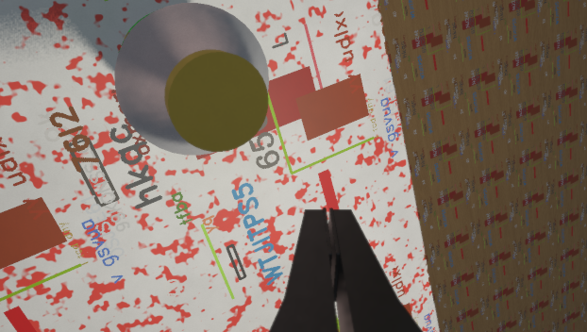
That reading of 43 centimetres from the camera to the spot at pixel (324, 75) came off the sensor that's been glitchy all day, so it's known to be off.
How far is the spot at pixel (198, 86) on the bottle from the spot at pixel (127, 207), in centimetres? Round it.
roughly 19 centimetres

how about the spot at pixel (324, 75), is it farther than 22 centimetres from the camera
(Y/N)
Y

